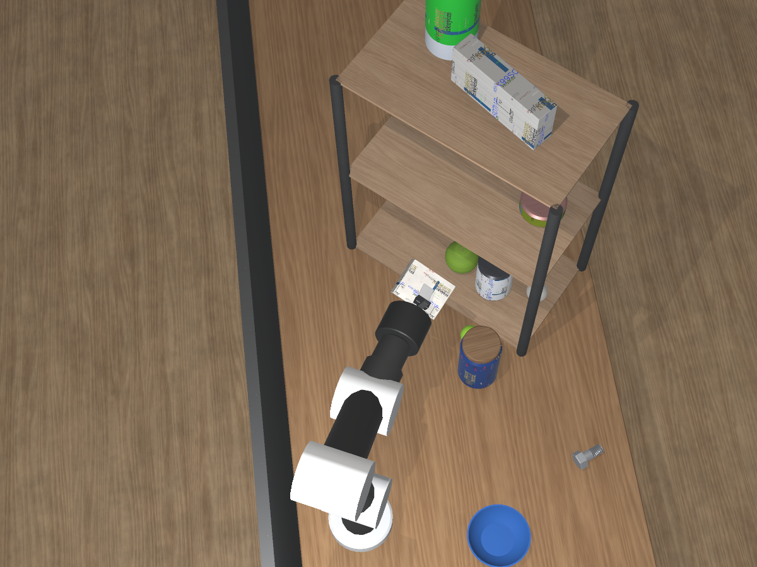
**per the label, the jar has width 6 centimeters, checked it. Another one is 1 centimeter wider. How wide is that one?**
7 centimeters.

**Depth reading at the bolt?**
171 centimeters.

